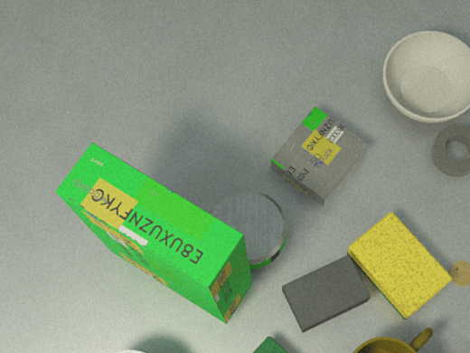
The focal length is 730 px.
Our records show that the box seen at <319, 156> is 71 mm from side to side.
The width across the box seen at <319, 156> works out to 71 mm.
